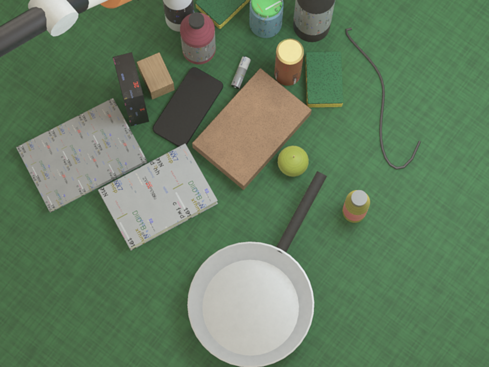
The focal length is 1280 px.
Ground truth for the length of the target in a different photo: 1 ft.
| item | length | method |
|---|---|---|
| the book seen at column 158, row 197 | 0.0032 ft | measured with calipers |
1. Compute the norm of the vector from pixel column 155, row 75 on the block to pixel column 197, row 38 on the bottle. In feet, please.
About 0.4 ft.
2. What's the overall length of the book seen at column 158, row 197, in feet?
It looks closer to 0.6 ft, so I'd double-check that 0.0032 ft.
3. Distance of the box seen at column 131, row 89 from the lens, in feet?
About 7.8 ft.
